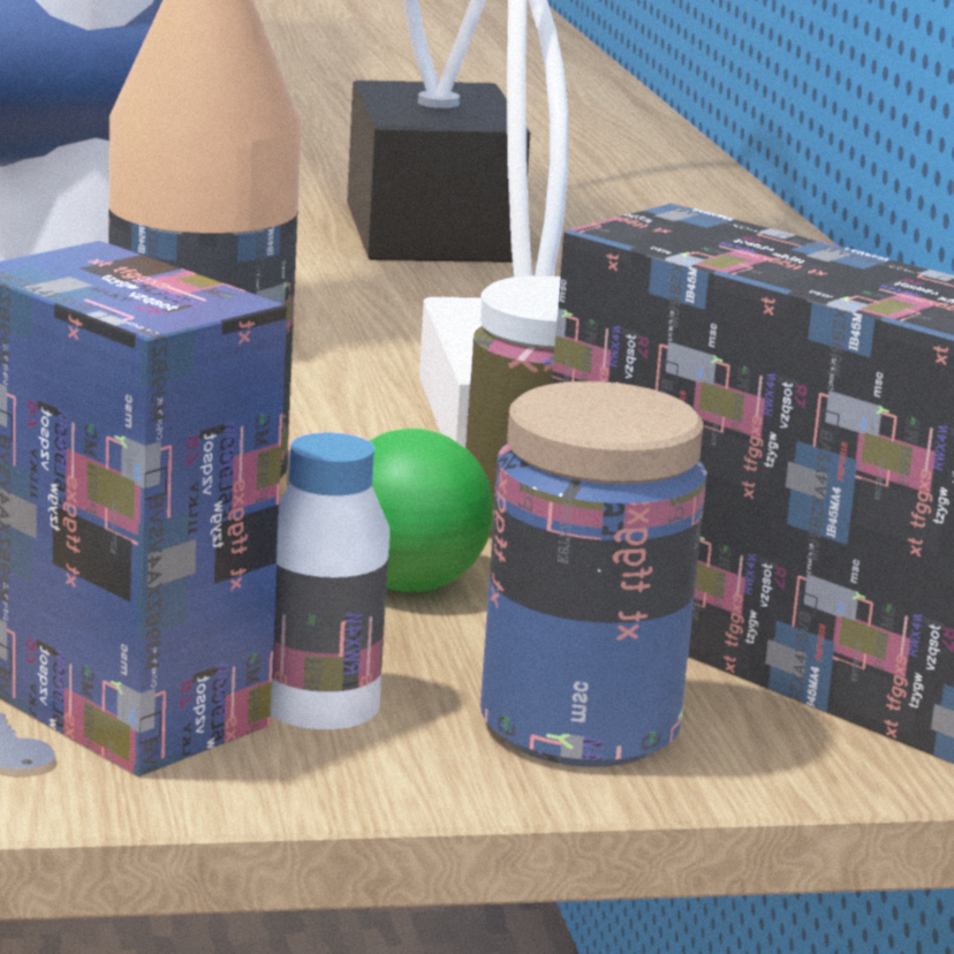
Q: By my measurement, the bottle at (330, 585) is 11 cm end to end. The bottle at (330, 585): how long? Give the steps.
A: Real size ≈ 11.0 cm (as stated)
So the length is 11.0 cm.
